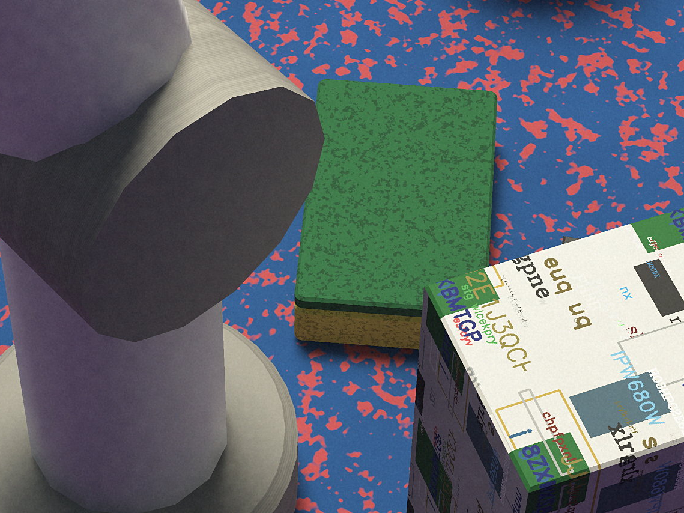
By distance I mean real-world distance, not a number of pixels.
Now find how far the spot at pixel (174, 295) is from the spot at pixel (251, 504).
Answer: 0.123 meters
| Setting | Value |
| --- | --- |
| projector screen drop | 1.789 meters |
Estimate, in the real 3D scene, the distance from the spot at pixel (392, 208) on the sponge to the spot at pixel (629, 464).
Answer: 0.278 meters
